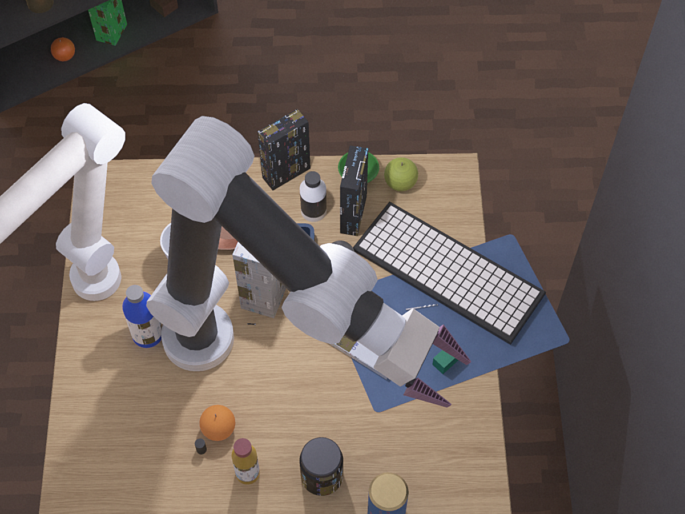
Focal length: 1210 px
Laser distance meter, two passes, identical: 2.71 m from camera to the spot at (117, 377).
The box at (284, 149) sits 2.84 m from the camera.
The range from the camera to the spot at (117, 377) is 2.71 m.
